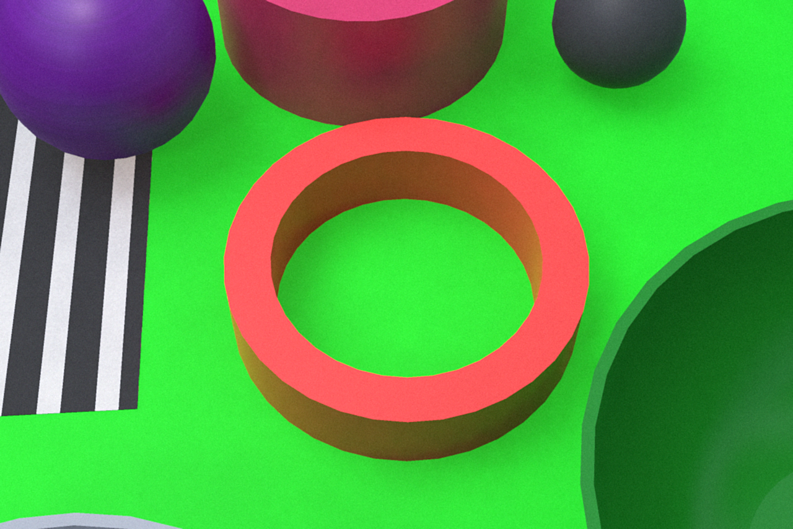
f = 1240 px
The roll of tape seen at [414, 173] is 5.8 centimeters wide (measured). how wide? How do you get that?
Real span = 5.8 cm (given)
No estimate is needed, so the answer is 5.8 cm.
